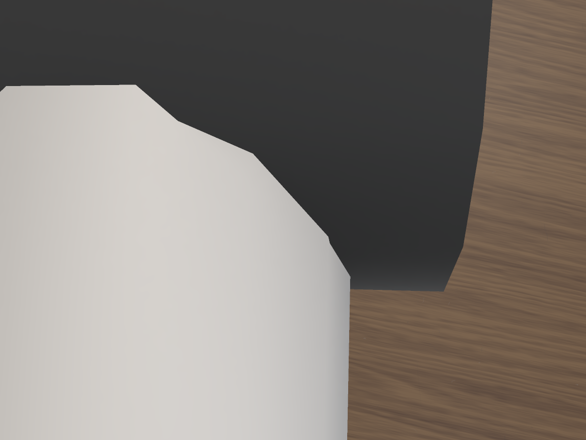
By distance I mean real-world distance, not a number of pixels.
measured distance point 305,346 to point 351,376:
113.6 centimetres
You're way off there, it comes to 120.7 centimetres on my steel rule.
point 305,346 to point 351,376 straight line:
120.7 centimetres
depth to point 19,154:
17.7 centimetres
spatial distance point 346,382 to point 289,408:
2.8 centimetres
